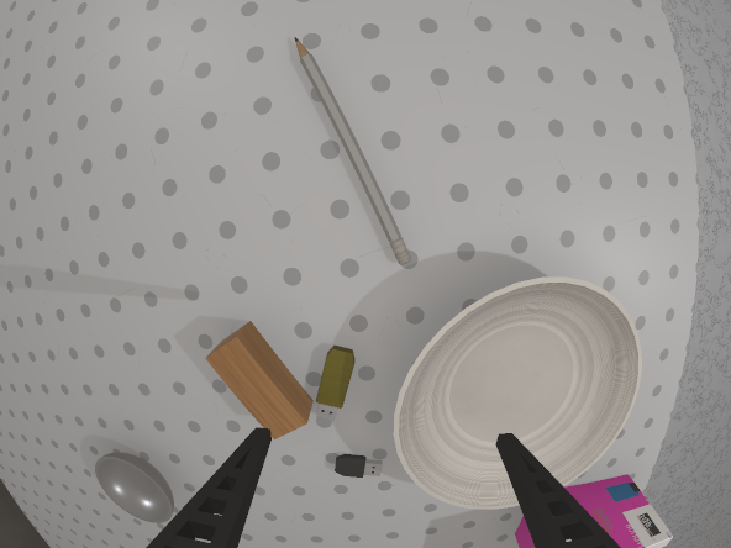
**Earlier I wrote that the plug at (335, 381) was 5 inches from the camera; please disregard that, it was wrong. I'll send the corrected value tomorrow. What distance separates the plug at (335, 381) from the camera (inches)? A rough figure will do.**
8 inches

